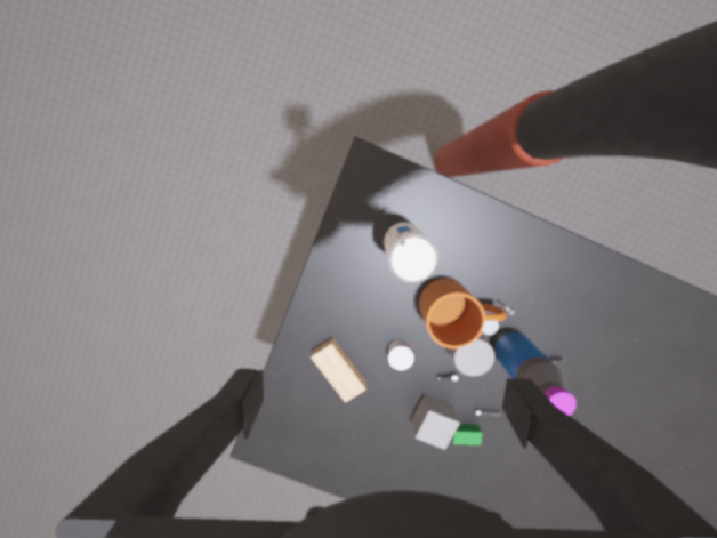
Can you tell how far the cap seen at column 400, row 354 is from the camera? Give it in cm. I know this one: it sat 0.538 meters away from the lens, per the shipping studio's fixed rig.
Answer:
53.8
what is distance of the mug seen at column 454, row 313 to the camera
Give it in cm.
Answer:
54.6
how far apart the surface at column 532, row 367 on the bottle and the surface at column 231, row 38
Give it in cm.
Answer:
108.9
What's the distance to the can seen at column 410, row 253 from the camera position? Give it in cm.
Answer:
39.9
